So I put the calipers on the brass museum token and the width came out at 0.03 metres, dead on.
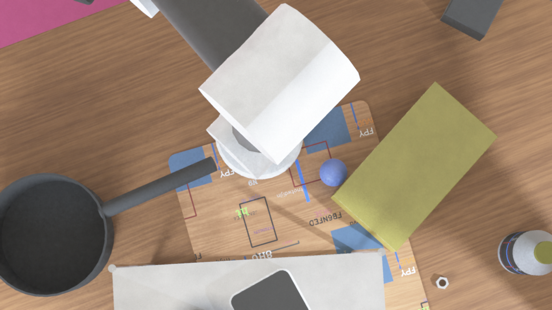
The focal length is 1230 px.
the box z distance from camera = 1.71 metres
